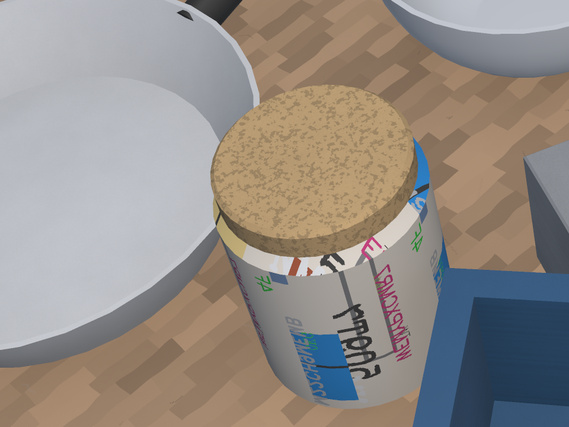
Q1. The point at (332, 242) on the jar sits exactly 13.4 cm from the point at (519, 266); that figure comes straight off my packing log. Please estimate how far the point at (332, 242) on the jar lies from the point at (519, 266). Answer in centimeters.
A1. 13.4 cm

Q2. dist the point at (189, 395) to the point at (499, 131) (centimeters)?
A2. 18.6 cm

